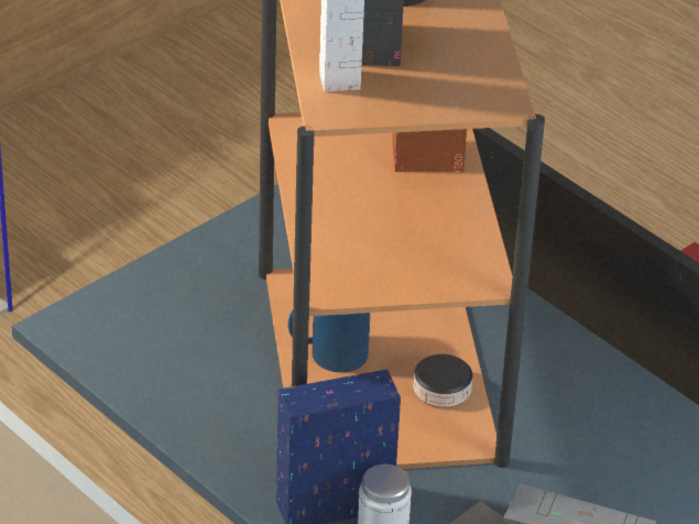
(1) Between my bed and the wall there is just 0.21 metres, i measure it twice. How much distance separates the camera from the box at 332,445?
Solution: 3.3 metres
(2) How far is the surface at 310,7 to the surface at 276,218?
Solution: 0.68 metres
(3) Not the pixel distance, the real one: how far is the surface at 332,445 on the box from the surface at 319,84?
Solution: 0.5 metres
